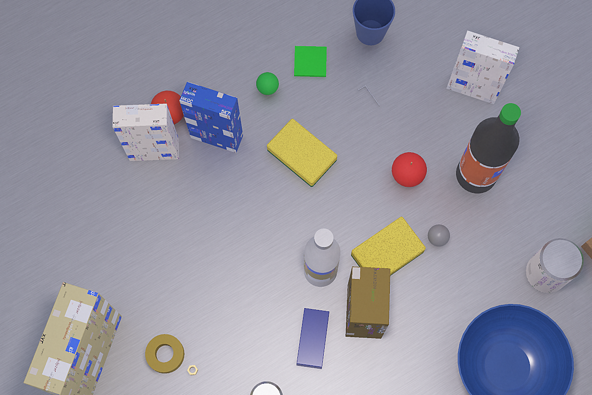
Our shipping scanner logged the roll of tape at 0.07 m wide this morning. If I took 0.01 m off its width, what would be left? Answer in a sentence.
Going by the figure you gave, it's 0.06 m.
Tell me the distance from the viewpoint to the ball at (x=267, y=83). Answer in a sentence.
It's 1.91 m away.
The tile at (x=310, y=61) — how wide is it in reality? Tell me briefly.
0.06 m
